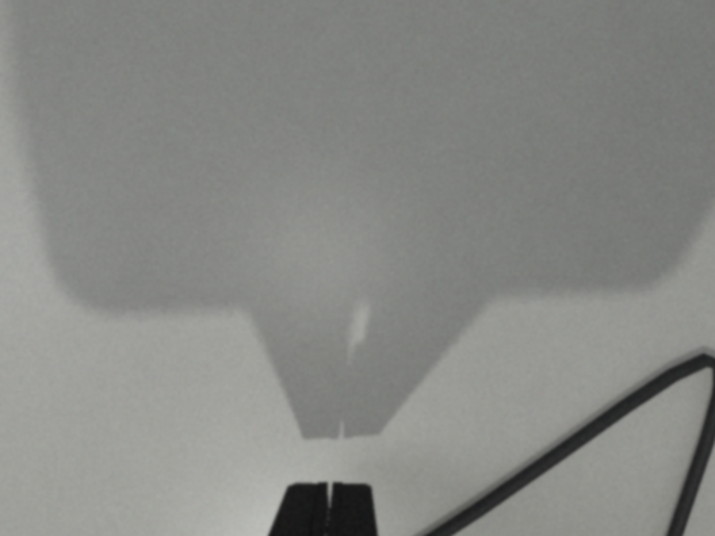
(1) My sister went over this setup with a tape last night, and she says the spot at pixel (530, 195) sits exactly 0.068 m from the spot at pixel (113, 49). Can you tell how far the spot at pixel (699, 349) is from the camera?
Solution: 0.105 m
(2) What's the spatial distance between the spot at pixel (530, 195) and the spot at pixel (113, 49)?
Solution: 0.068 m
